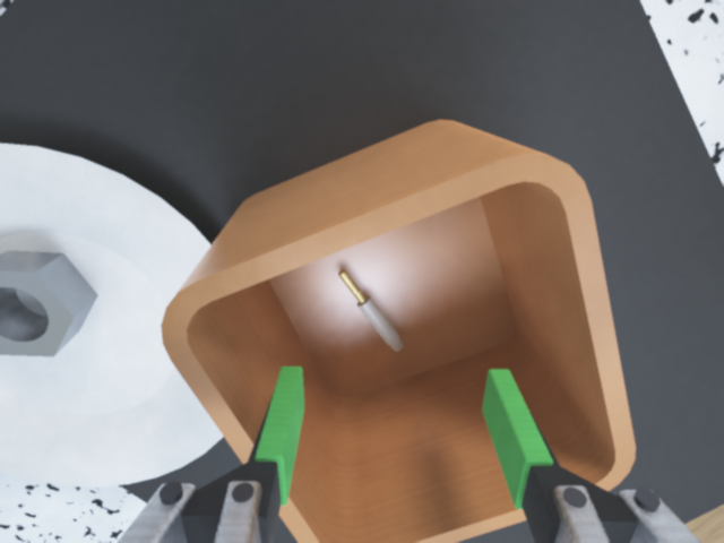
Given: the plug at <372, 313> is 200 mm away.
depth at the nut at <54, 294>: 172 mm
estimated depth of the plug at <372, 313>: 200 mm
